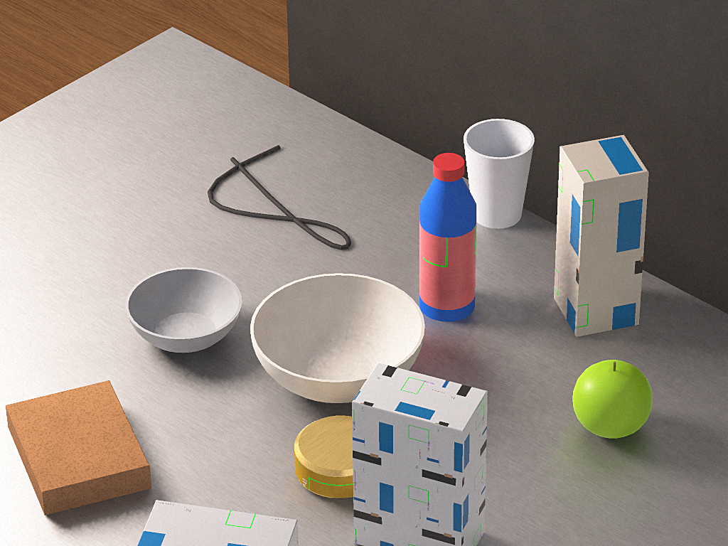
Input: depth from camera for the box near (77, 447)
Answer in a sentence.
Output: Along the camera's viewing axis, the box near (77, 447) is 2.53 metres out.
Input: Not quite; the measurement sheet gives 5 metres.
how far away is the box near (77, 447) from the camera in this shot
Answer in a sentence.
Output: Relative to the camera, the box near (77, 447) sits at a depth of 5 metres.
